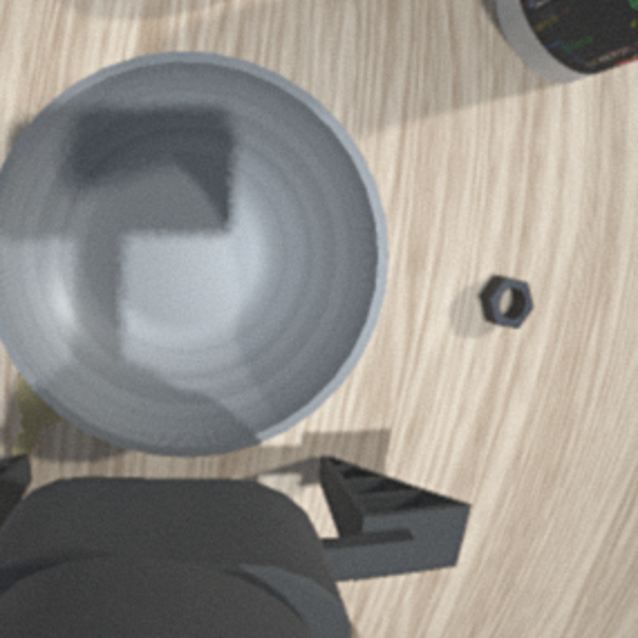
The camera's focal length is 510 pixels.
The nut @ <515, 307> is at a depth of 6.7 inches.
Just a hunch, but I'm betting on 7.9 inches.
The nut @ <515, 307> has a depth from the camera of 6.7 inches.
